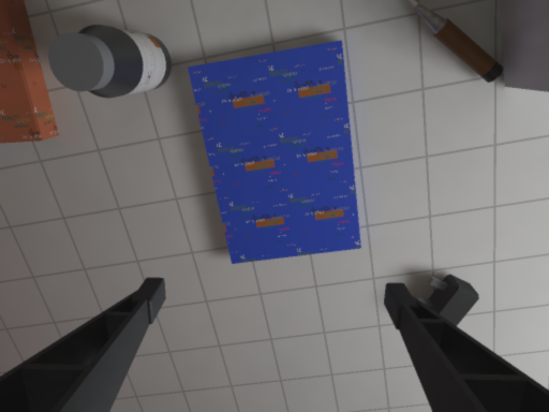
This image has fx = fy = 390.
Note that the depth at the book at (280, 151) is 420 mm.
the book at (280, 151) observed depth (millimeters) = 420
